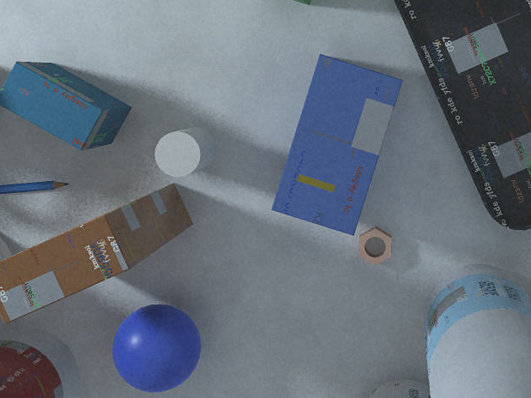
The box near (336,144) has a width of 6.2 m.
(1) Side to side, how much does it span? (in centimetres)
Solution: About 6.2 cm, going by the photo. Is 6.2 m a typo?
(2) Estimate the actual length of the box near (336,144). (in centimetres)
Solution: 11.8 cm
